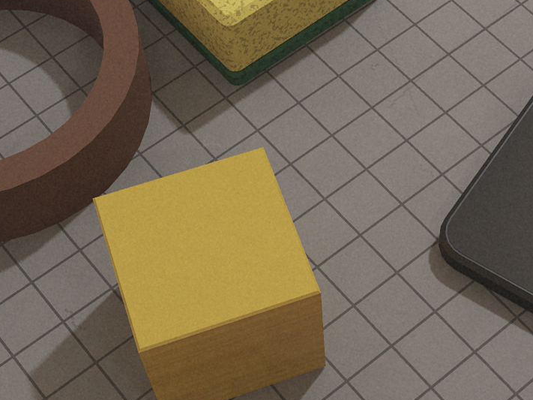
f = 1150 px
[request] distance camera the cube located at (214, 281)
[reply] 0.269 meters.
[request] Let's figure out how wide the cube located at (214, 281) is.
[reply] My estimate is 0.043 meters.
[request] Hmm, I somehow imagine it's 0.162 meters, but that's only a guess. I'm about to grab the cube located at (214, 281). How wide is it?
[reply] It's about 0.043 meters across.
